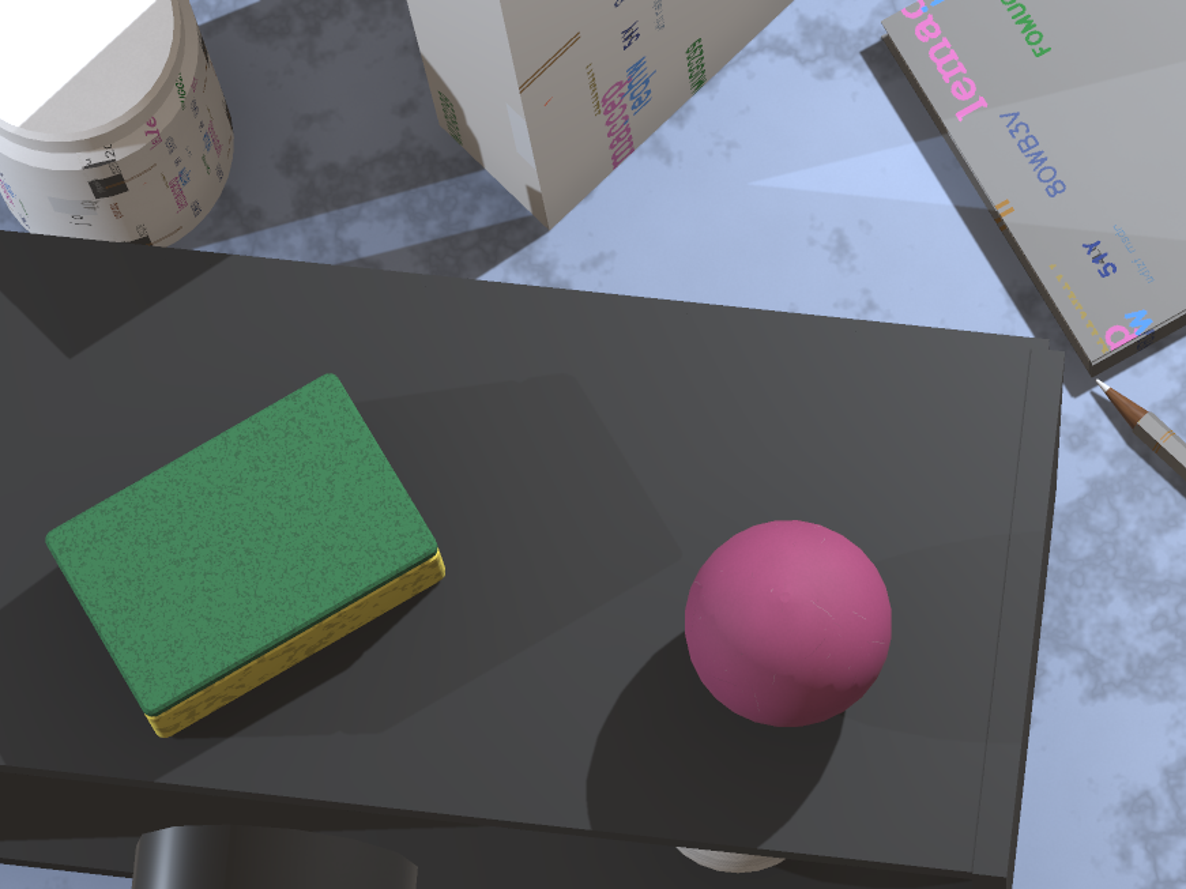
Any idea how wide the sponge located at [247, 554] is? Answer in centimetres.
I'd put it at 7 cm.
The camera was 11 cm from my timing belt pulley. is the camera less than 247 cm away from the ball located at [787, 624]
Yes.
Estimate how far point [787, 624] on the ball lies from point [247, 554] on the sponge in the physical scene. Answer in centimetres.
~17 cm
